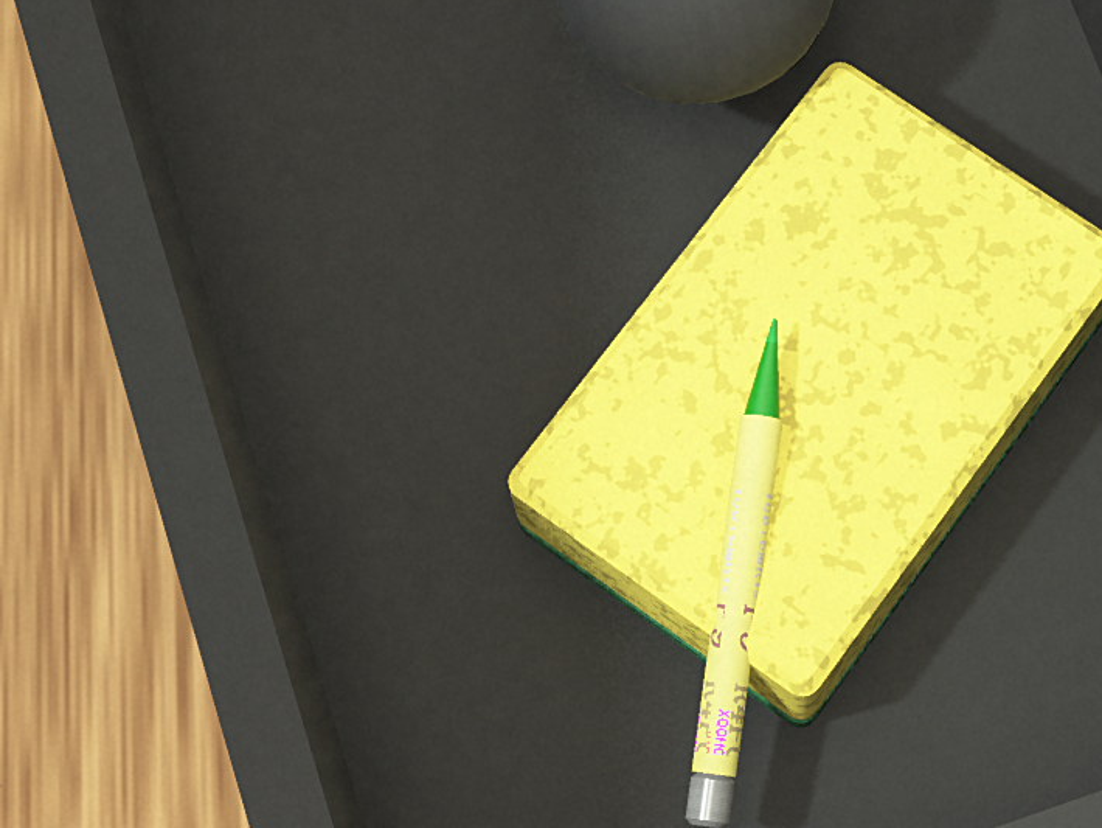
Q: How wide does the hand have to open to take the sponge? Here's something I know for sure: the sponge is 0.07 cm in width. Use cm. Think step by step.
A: 0.07 cm can't be right, so I'll go by the picture.
Depth ≈ 54.1 cm
Edge pixels: (665, 275), (974, 499)
Apparent size = sqrt((974 - 665)^2 + (499 - 275)^2) = 382 px
Focal length ≈ 3040 px
Real size = depth * apparent size / focal length = 54.1 * 382 / 3040 = 6.8 cm
